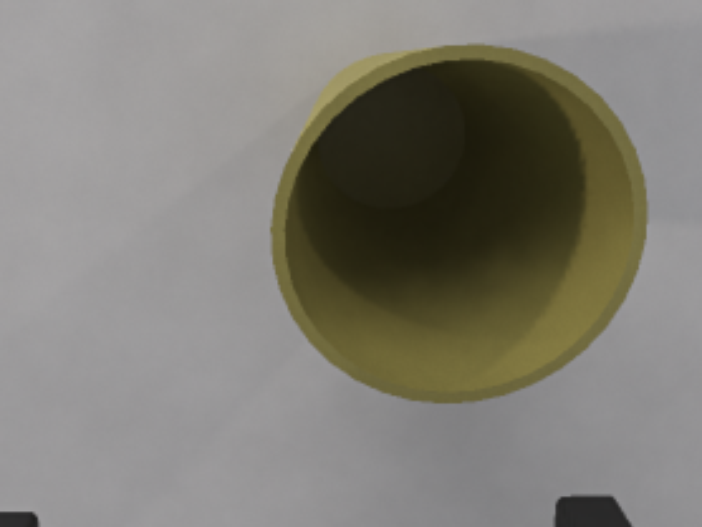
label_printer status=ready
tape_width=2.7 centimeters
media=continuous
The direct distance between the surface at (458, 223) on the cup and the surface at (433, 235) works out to 0.9 centimeters.
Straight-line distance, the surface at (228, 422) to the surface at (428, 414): 7.8 centimeters.
